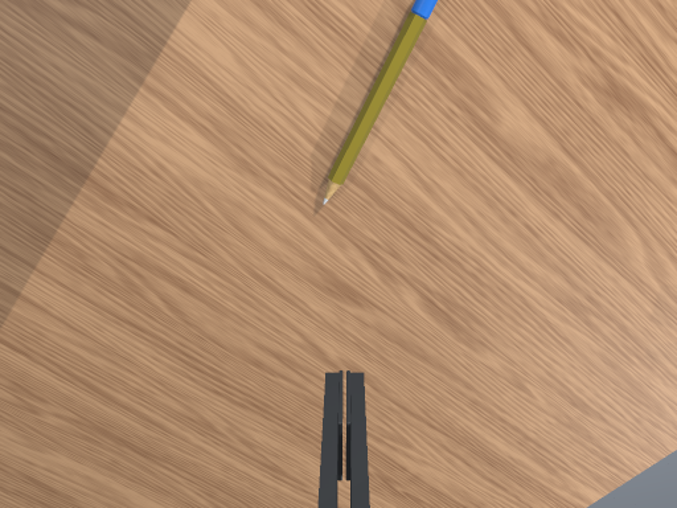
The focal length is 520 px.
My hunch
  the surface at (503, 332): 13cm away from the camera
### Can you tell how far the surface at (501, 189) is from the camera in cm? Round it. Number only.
30

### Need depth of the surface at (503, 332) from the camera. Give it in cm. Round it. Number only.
34

